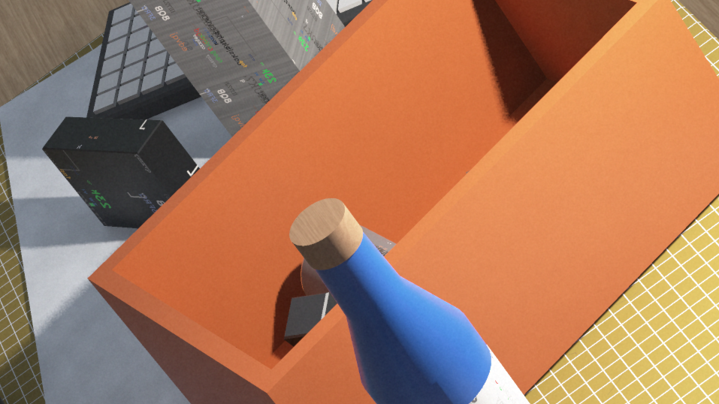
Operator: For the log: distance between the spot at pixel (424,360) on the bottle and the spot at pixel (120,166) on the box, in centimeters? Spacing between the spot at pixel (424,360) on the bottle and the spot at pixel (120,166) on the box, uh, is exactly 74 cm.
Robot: Straight line: 74 cm.
